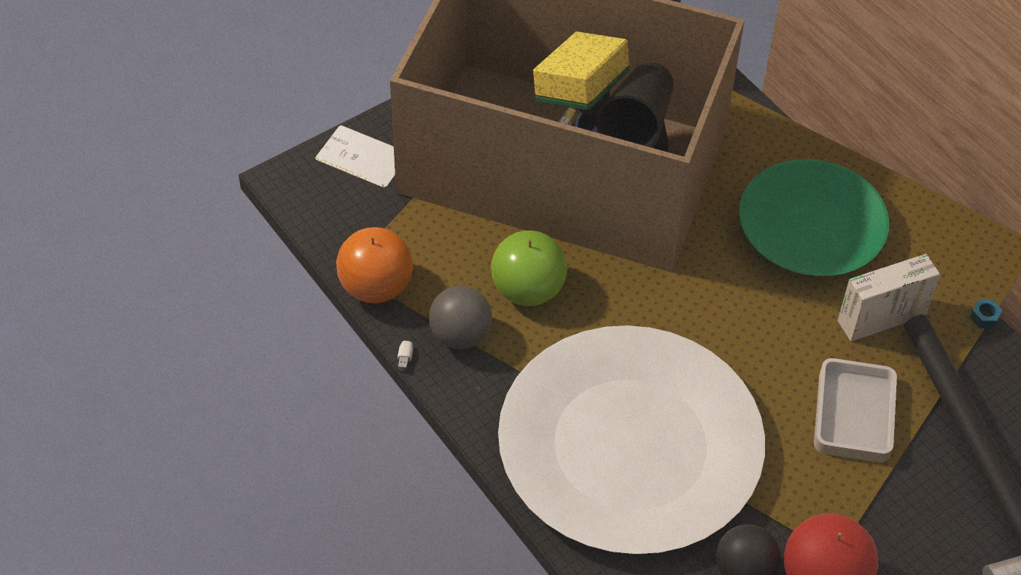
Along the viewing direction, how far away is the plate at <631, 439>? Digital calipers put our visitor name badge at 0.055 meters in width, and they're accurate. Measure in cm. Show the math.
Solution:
Real size ≈ 24.8 cm
Edge pixels: (499, 439), (764, 439)
Size in pixels = 764 − 499 = 265 px
Focal length ≈ 1800 px
Depth = focal length × real size ÷ size in pixels = 1800 × 24.8 ÷ 265 = 168.5 cm
